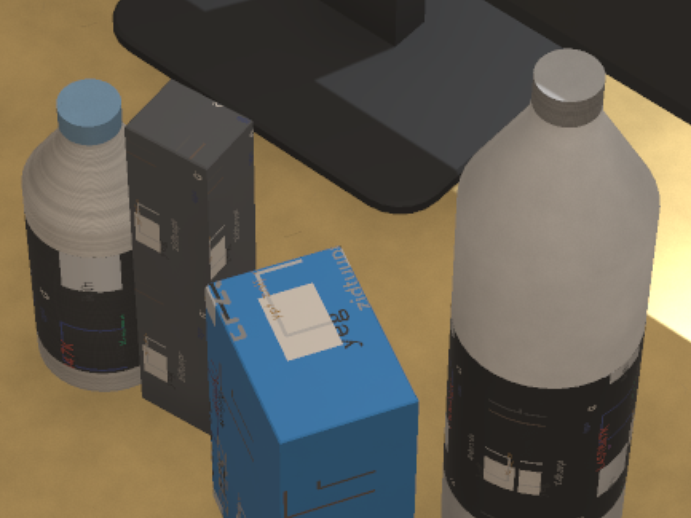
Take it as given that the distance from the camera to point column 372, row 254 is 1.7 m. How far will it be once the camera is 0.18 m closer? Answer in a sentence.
Going by the figure you gave, it's 1.52 m.
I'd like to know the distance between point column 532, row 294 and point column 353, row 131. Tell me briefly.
0.35 m
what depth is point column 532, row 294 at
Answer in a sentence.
The depth is 1.41 m.
